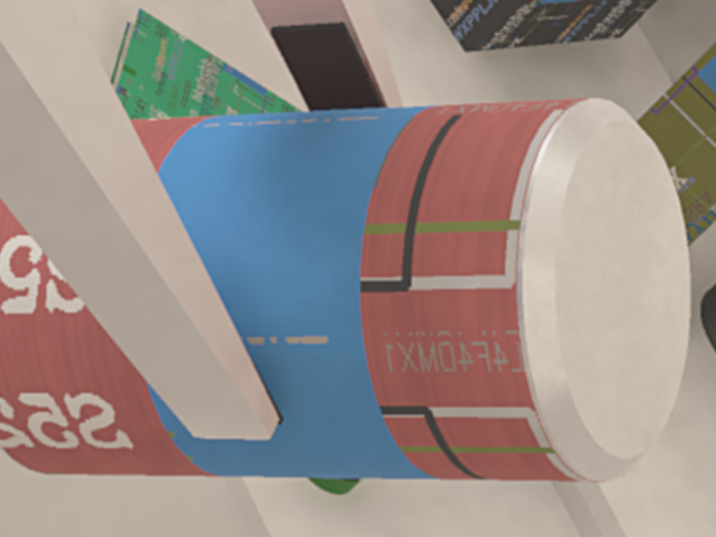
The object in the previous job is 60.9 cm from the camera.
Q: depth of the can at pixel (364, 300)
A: 57 cm
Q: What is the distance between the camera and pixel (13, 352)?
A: 60.5 cm
